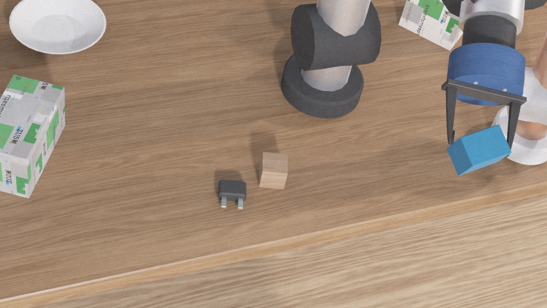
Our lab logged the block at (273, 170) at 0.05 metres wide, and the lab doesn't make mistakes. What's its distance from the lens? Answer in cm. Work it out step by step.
Physical size = 5.0 cm (as stated)
Edge pixels: (259, 169), (288, 172)
Apparent size = √((288 - 259)² + (172 - 169)²) = 29 px
Focal length ≈ 940 px
Depth = focal length · physical size / apparent size = 940 · 5.0 / 29 = 162.1 cm
